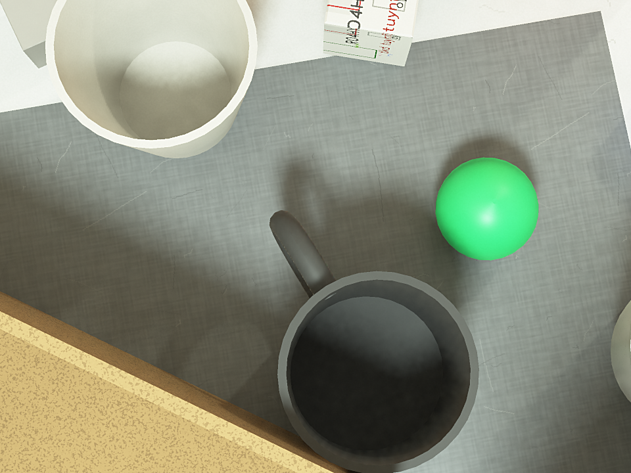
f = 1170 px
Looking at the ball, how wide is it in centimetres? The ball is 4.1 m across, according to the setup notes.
It looks closer to 4.1 centimetres, so I'd double-check that 4.1 m.
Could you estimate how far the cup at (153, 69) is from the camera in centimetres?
Approximately 50.2 centimetres.
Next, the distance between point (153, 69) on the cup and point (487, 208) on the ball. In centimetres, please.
roughly 15.7 centimetres
